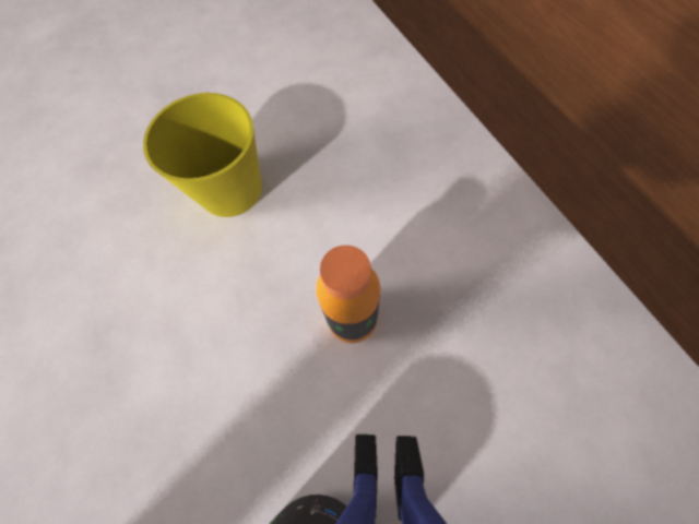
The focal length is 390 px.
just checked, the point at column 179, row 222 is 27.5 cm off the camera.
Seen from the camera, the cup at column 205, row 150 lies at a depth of 27.2 cm.
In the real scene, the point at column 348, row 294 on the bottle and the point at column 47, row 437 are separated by 20.5 cm, point to point.
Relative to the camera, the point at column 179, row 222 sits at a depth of 27.5 cm.
